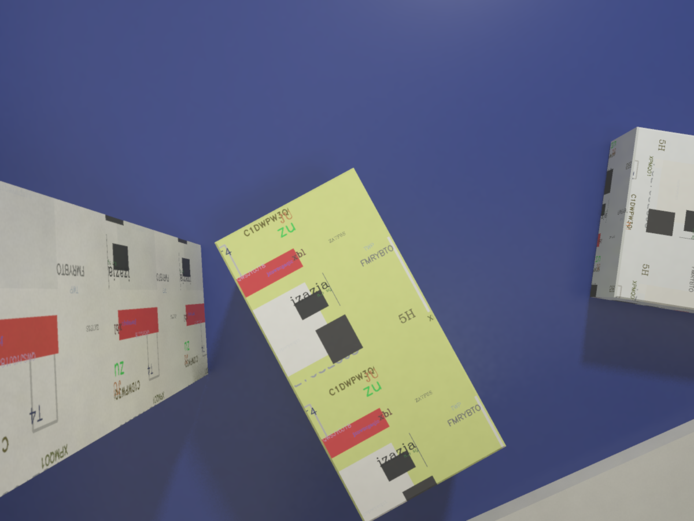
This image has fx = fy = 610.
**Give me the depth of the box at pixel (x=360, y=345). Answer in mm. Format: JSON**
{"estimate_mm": 239}

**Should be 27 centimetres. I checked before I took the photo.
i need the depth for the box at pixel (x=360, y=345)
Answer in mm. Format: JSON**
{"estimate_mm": 270}

